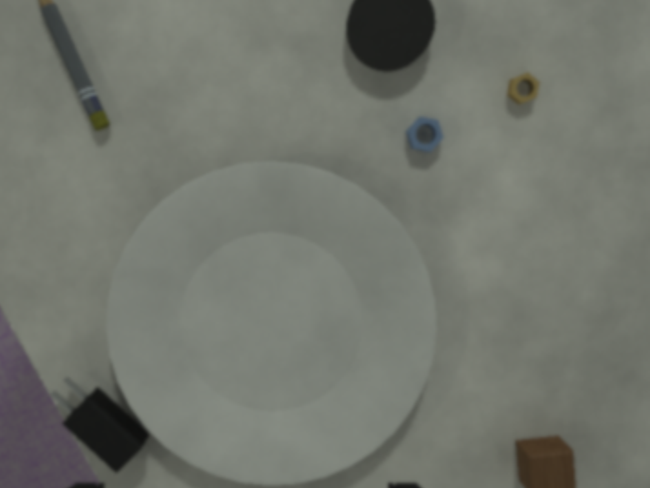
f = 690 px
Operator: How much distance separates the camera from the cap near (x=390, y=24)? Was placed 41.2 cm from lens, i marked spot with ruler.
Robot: 41.2 cm
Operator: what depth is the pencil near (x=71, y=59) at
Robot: 41.2 cm
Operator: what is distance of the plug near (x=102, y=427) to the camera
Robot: 41.7 cm
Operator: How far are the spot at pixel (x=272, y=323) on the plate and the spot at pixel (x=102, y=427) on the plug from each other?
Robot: 12.5 cm
